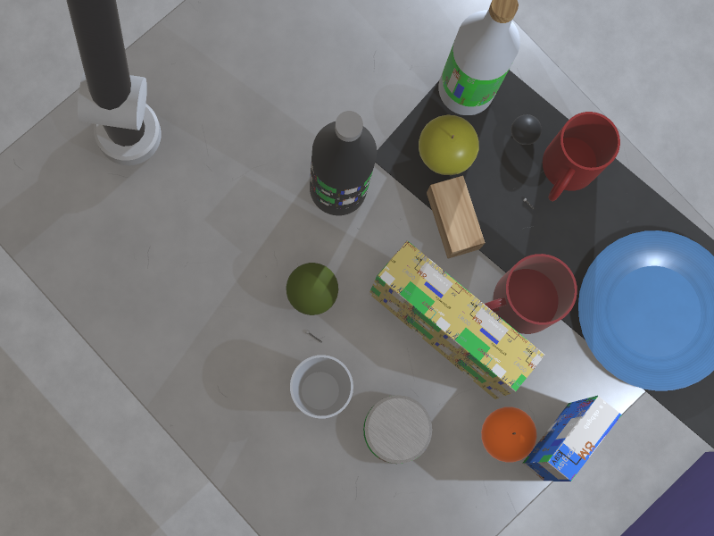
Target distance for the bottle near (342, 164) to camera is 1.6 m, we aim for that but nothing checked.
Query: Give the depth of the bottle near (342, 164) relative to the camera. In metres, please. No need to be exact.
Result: 1.4 m
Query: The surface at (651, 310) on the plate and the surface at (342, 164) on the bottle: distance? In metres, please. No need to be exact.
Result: 0.5 m
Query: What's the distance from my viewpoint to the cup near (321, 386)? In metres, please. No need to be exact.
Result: 1.6 m
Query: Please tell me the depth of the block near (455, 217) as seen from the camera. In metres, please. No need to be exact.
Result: 1.6 m
